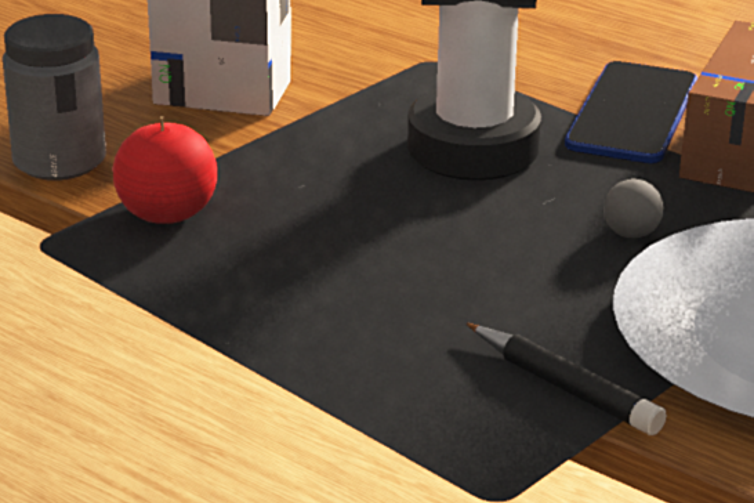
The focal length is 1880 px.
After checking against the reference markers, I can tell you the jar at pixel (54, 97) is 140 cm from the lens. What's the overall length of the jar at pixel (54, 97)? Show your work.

Depth = 140.0 cm (your figure)
Opposite edges: (47, 13), (60, 179)
Apparent size = sqrt((60 - 47)^2 + (179 - 13)^2) = 167 px
Physical size = depth * apparent size / focal length = 140.0 * 167 / 1880 = 12.4 cm
